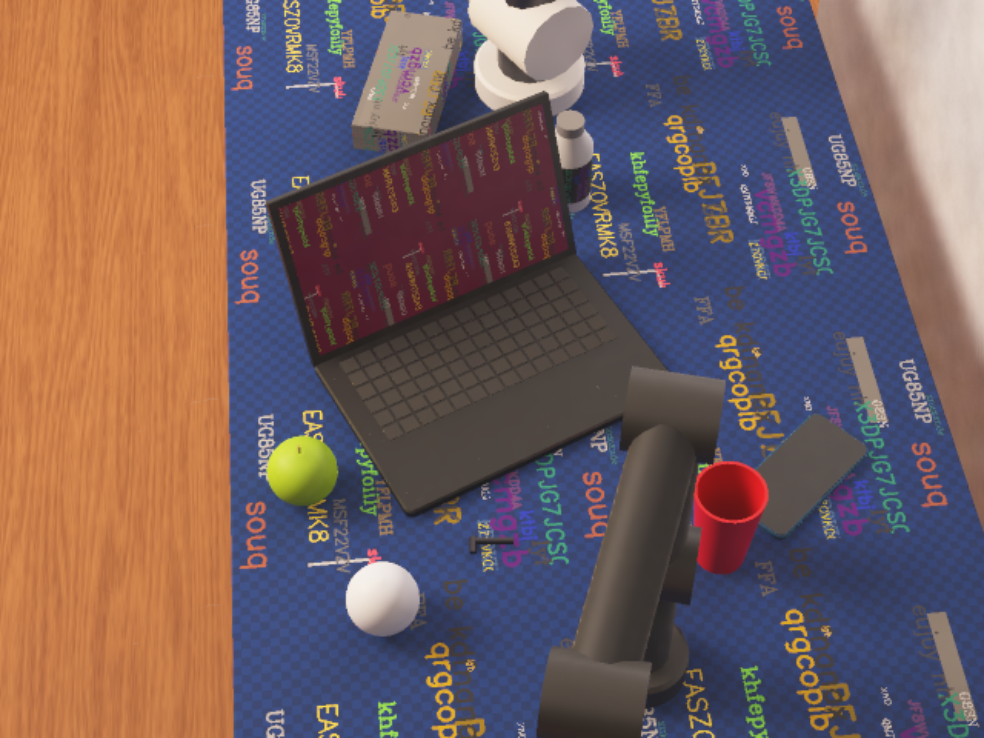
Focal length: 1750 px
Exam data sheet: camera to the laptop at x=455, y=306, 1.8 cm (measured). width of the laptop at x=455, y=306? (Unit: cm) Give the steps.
1.8 cm can't be right, so I'll go by the picture.
Depth ≈ 181.4 cm
Edges: (315, 370), (577, 255)
Size in pixels = sqrt((577 - 315)^2 + (370 - 255)^2) = 286 px
Physical size = depth * size in pixels / focal length = 181.4 * 286 / 1750 = 29.6 cm
